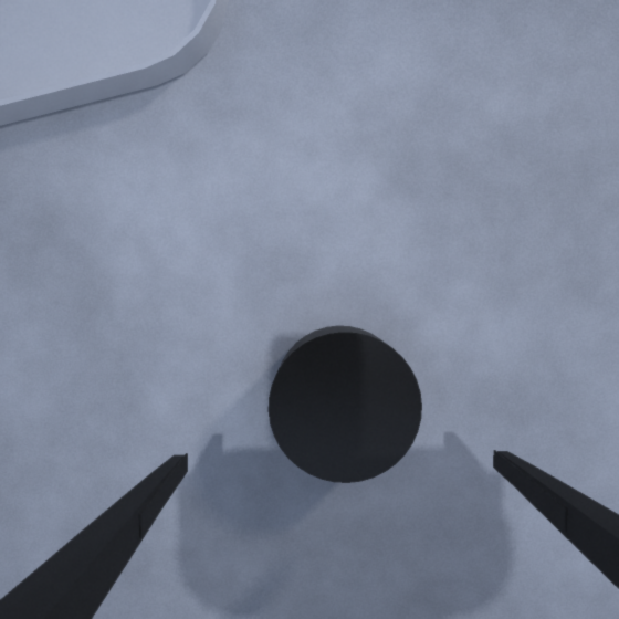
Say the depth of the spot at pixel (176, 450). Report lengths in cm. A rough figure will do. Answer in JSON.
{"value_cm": 15}

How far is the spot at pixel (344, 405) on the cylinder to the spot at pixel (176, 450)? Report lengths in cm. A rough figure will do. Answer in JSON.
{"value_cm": 8}

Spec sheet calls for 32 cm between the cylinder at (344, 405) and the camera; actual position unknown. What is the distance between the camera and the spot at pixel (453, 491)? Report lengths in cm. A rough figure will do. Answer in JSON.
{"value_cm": 15}

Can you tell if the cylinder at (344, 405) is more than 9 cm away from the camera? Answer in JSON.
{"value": true}

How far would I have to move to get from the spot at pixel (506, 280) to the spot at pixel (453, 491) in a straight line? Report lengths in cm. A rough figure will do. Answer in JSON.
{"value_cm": 9}

